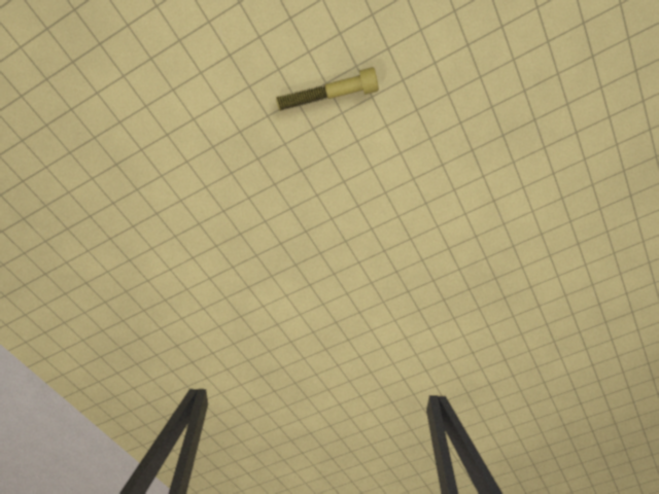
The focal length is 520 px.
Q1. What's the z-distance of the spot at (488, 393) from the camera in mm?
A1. 488

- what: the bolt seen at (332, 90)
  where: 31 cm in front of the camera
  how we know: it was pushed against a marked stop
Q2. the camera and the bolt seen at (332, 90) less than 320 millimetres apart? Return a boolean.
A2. true

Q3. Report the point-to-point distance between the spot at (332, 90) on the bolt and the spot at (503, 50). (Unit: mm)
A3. 105

